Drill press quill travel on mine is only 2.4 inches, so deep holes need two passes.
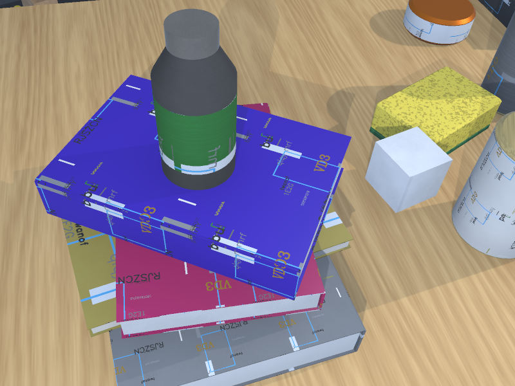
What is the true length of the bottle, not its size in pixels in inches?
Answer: 4.5
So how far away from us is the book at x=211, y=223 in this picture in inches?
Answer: 13
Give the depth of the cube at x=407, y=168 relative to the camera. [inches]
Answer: 17.7
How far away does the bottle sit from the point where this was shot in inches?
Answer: 11.5
